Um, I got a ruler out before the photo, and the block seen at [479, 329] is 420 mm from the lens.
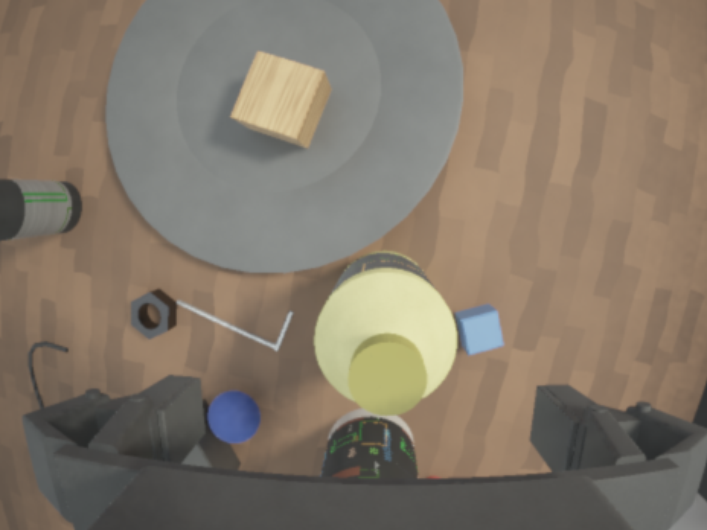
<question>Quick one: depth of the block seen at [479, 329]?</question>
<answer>According to the information above, 420 mm.</answer>
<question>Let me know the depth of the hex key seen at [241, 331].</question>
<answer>That's 465 mm.</answer>
